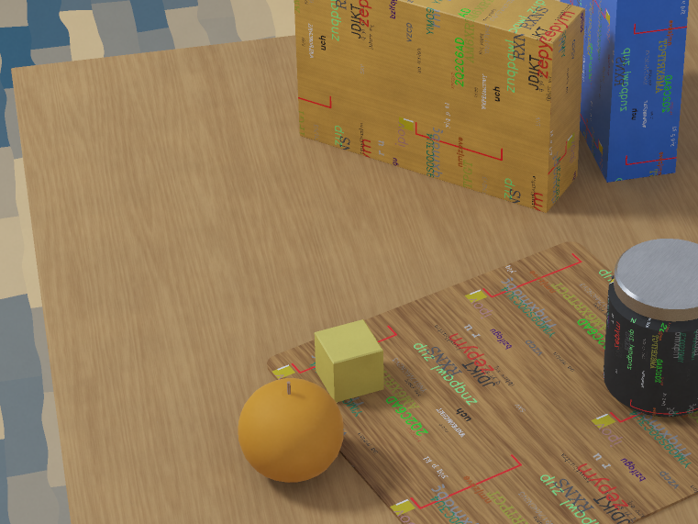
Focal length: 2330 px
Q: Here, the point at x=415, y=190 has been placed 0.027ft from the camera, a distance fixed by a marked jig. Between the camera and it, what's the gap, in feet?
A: It looks closer to 6.4ft, so I'd double-check that 0.027ft.
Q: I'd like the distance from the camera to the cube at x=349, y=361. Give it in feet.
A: Roughly 5.6ft.
